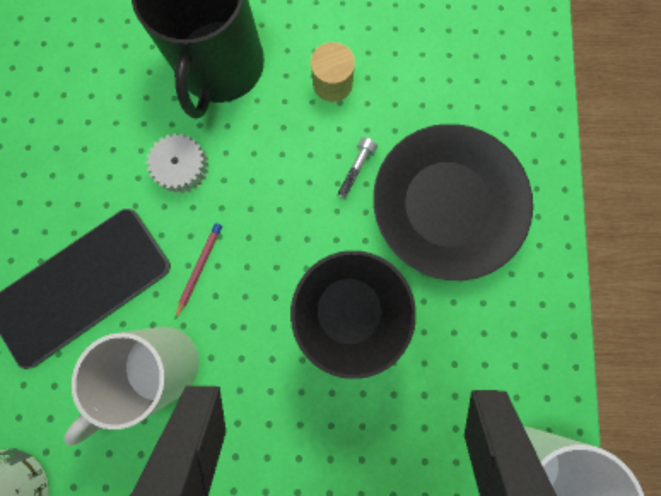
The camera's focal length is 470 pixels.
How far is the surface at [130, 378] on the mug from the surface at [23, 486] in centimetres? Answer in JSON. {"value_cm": 10.5}
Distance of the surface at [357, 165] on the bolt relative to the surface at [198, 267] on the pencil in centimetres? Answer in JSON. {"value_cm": 17.3}
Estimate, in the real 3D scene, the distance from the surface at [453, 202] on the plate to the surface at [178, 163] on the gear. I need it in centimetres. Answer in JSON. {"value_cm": 25.7}
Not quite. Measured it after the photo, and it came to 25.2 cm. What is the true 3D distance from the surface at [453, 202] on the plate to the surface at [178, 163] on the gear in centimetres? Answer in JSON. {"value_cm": 25.2}
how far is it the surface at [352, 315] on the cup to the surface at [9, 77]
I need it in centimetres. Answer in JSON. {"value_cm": 40.1}
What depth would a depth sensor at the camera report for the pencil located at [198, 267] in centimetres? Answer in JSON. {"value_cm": 42.1}
